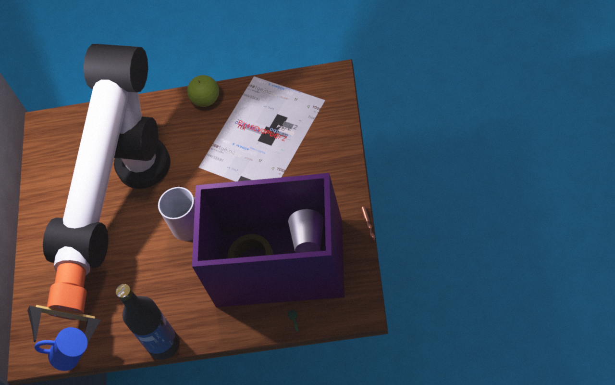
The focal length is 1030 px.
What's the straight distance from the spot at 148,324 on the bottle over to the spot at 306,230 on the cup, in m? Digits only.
0.4

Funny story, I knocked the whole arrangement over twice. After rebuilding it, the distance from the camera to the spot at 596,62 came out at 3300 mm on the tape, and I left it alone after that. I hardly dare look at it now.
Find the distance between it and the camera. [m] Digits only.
3.3

